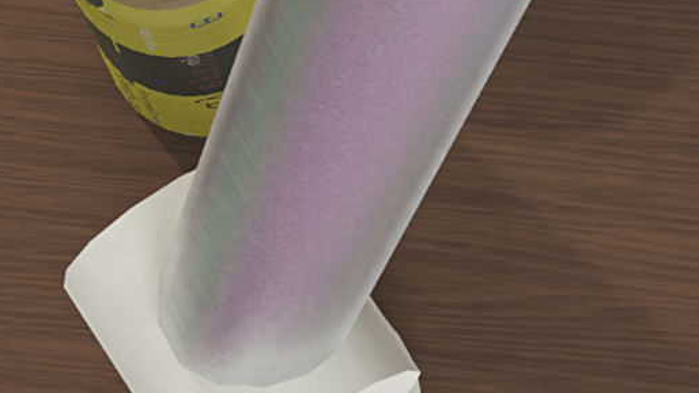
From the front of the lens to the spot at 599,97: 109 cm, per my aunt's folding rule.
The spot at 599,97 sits 109 cm from the camera.
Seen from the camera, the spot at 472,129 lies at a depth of 109 cm.
